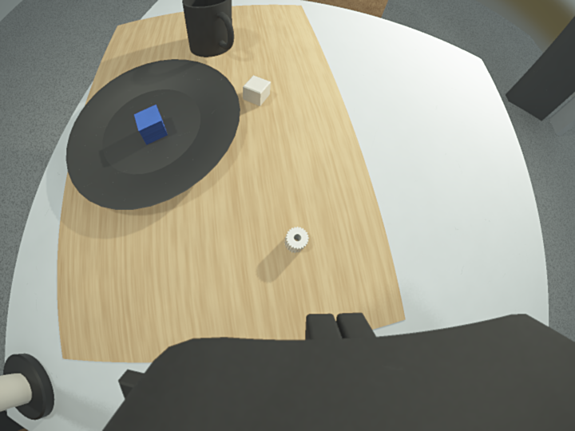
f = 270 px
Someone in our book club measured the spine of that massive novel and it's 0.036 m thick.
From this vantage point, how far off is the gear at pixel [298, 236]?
Maybe 0.29 m.
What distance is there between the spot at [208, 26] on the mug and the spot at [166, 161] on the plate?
Approximately 0.223 m.
